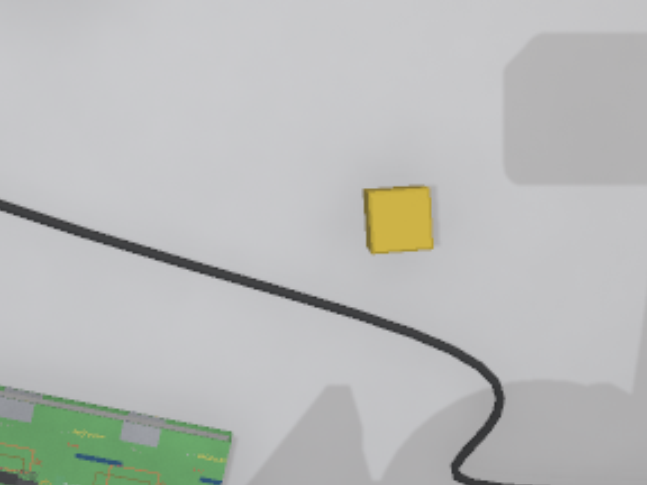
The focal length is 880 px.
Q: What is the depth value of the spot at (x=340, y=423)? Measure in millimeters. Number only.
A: 421
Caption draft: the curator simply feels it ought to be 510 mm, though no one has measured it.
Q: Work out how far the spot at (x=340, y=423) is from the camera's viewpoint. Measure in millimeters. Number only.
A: 421
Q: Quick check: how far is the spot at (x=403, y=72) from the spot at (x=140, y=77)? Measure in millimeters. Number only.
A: 117
